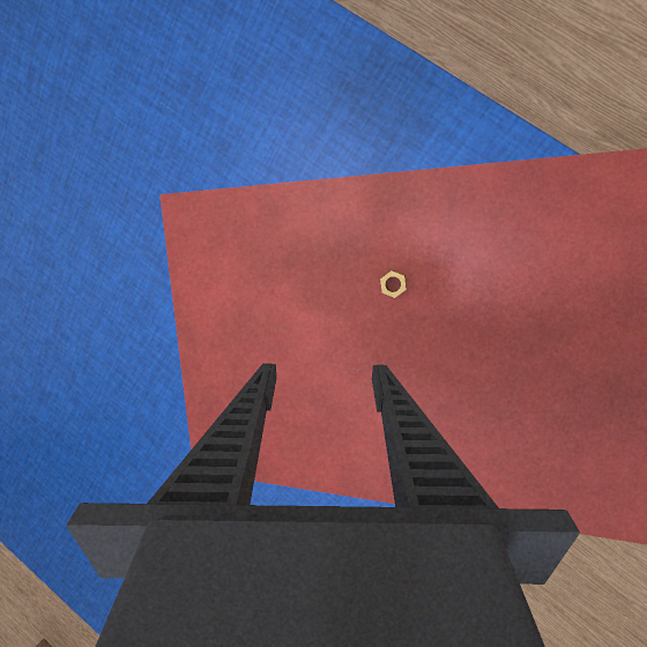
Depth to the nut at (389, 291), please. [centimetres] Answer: 38.7 centimetres from the camera.
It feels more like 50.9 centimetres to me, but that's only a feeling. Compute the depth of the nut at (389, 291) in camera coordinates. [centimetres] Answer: I'd estimate 38.7 centimetres.
